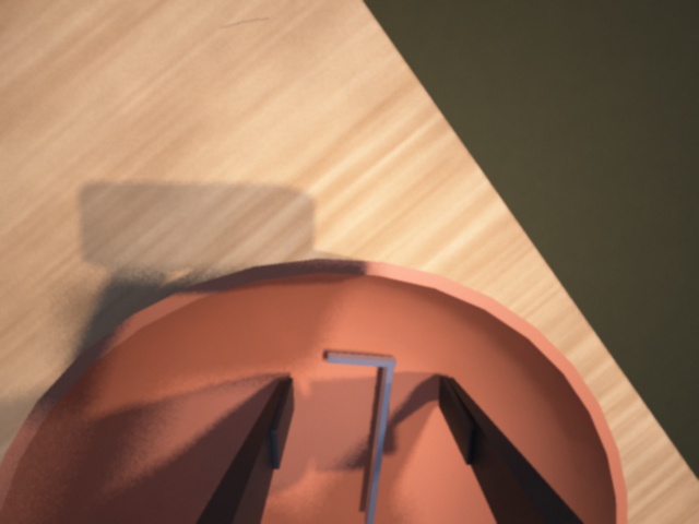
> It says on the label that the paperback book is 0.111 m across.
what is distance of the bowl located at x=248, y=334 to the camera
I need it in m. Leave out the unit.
0.084
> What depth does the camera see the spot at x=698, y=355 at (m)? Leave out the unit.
0.948
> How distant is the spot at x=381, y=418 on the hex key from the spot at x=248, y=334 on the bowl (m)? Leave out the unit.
0.052
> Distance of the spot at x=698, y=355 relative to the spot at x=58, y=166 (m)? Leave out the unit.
1.57
